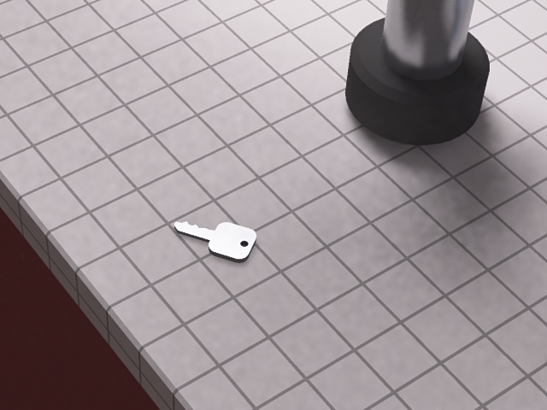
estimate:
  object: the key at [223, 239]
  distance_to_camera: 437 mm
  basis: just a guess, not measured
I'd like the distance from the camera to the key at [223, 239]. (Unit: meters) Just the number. 0.6
